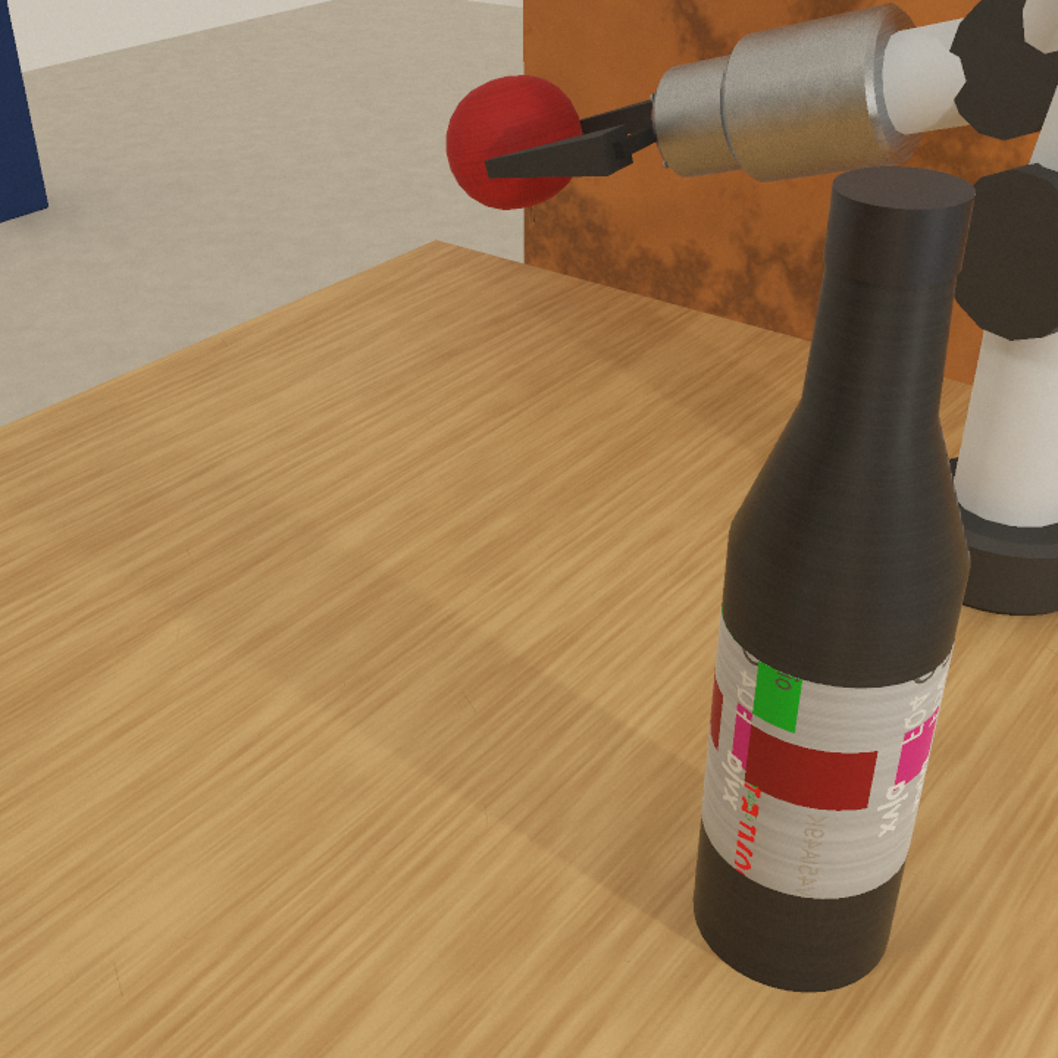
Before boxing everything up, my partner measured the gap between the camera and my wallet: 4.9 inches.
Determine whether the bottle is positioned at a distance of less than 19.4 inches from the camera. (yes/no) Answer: Yes.
